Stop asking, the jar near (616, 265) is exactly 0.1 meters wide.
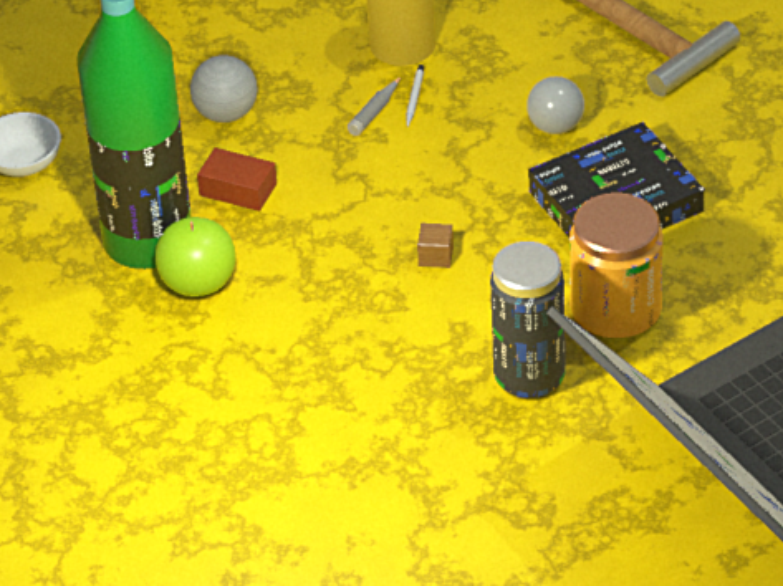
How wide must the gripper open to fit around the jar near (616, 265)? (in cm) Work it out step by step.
True span ~ 10.0 cm (as stated)
So the width is 10.0 cm.
